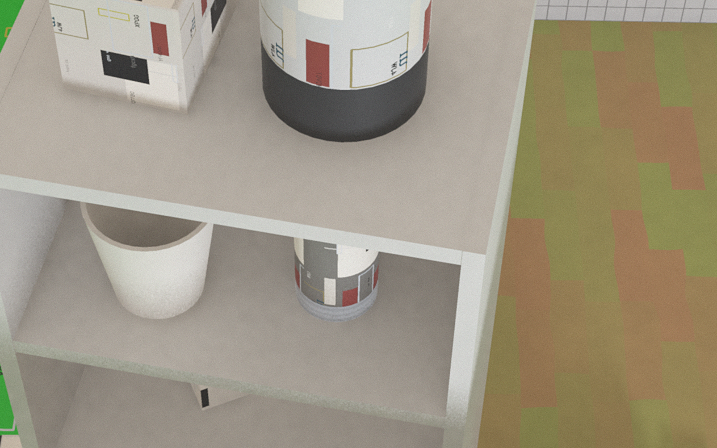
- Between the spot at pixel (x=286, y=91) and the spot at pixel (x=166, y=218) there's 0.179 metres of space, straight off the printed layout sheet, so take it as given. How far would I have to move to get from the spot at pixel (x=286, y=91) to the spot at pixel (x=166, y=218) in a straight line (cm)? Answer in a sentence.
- Measured point to point, the spot at pixel (x=286, y=91) and the spot at pixel (x=166, y=218) are 17.9 centimetres apart.
